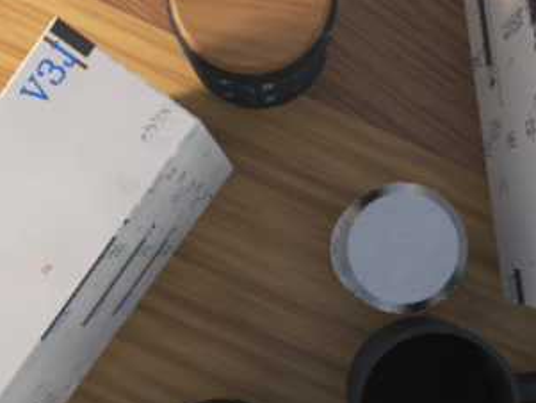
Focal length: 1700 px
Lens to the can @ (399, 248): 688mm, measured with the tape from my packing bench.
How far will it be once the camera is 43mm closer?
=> 645mm
